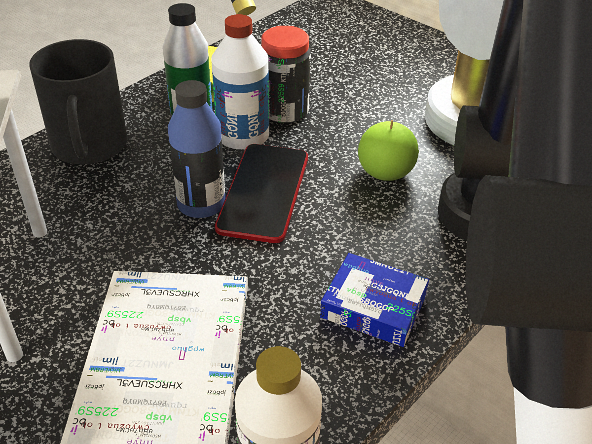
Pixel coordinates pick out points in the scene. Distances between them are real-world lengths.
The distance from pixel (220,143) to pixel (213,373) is 9.6 inches.
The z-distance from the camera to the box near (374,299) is 26.9 inches.
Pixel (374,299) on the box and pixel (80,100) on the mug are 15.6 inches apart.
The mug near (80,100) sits 32.5 inches from the camera.
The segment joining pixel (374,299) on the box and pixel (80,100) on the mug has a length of 15.6 inches.
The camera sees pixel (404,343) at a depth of 27.1 inches.
